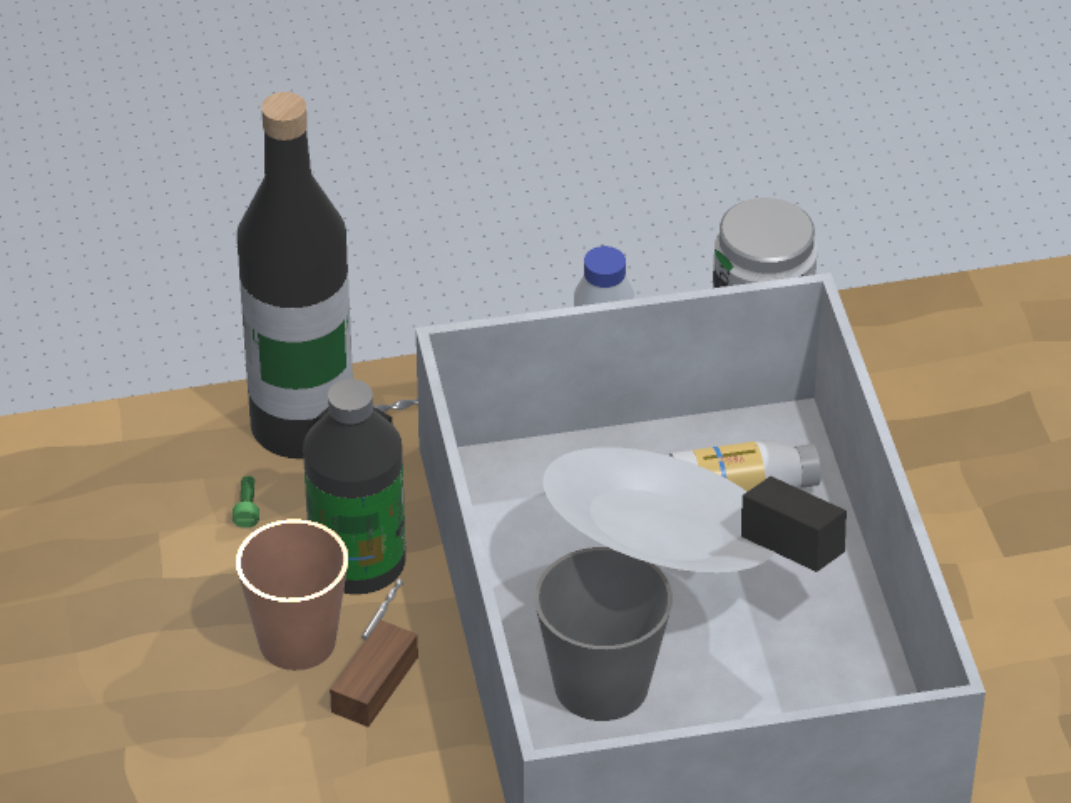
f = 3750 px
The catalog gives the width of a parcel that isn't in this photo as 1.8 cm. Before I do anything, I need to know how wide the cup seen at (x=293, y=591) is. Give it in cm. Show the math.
Depth ≈ 251.5 cm
Edge pixels: (245, 595), (342, 595)
Apparent span = 342 − 245 = 97 px
Real span = depth × apparent span / focal length = 251.5 × 97 / 3750 = 6.5 cm
